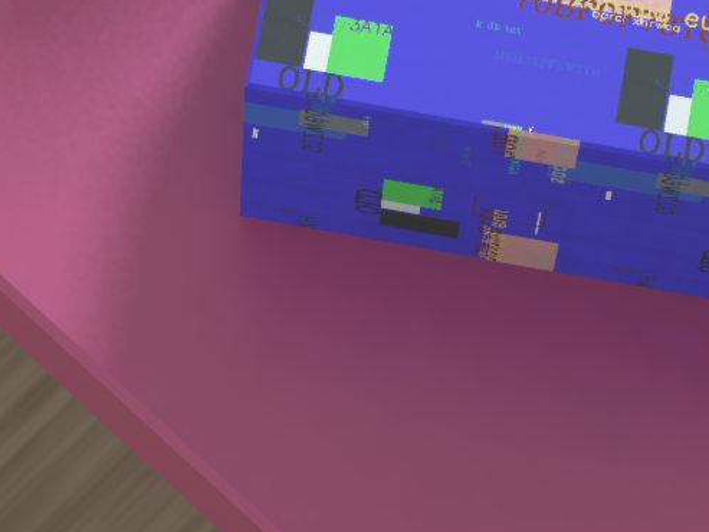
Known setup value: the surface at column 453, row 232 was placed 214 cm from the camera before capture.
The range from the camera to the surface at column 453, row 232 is 214 cm.
